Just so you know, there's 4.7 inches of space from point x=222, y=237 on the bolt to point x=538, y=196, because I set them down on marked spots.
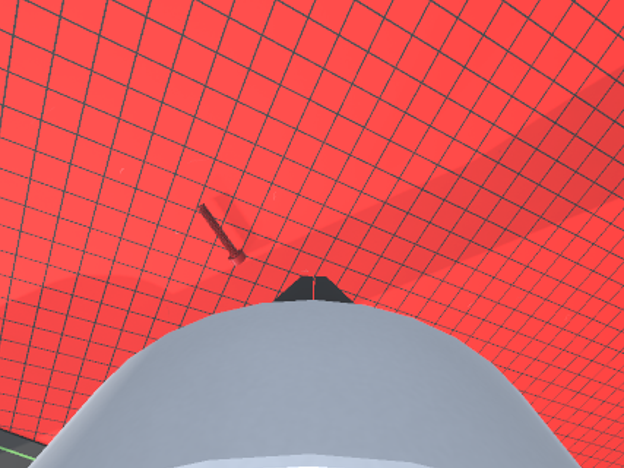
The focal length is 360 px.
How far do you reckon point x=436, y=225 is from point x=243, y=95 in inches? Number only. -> 3.3
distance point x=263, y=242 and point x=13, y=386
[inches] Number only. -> 4.9
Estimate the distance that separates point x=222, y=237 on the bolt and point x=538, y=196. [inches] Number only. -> 4.7
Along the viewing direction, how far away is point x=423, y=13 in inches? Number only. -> 4.1
